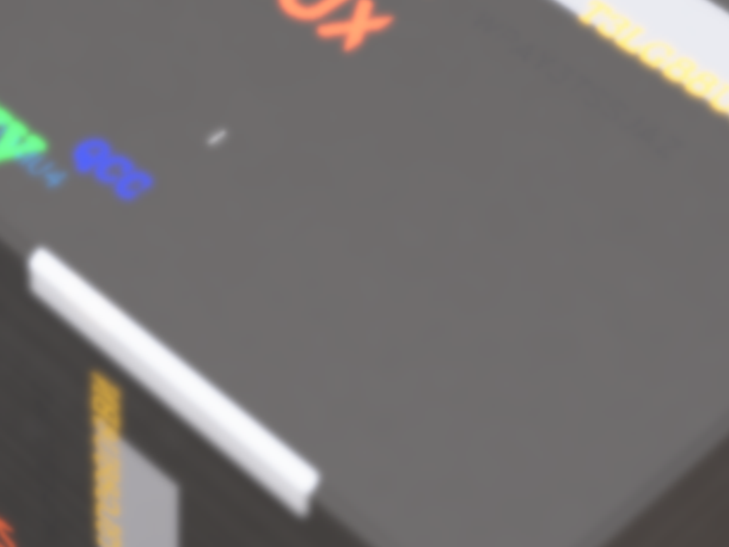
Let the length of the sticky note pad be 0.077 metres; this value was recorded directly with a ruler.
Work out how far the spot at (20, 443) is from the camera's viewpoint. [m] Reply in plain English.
0.168 metres, roughly.
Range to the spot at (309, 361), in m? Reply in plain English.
About 0.146 metres.
